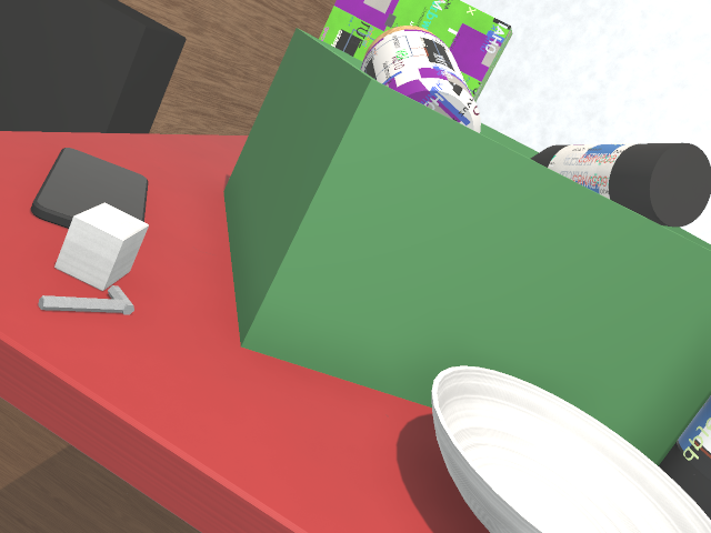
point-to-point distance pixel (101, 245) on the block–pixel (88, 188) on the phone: 13 cm
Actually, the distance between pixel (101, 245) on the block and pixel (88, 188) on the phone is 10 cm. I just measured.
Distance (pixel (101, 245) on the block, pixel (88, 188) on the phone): 10 cm
